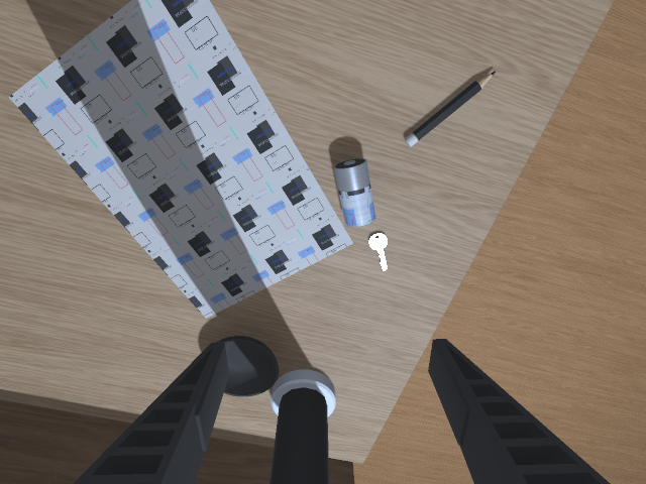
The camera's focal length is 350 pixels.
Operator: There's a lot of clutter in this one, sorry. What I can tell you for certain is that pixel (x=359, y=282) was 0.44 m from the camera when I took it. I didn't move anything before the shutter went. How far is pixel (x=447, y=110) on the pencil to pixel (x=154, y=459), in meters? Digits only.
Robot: 0.356
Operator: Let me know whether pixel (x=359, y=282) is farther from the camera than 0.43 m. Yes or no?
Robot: Yes.
